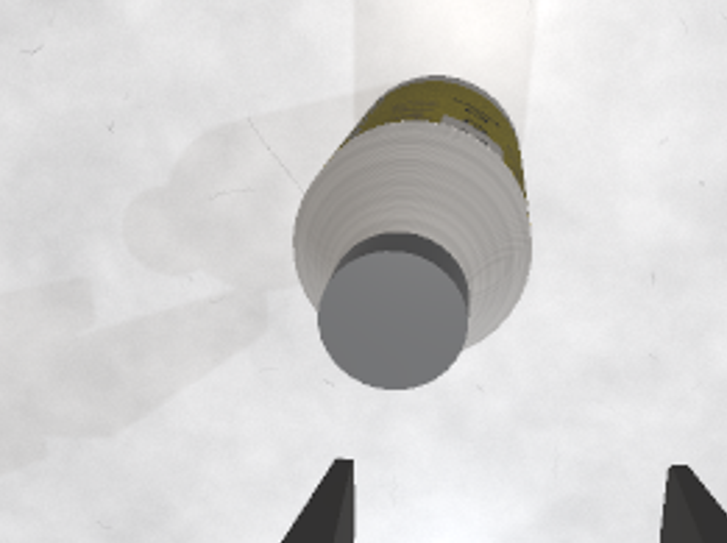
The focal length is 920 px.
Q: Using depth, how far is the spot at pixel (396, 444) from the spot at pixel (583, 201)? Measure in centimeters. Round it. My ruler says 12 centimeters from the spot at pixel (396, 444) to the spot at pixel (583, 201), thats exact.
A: 12
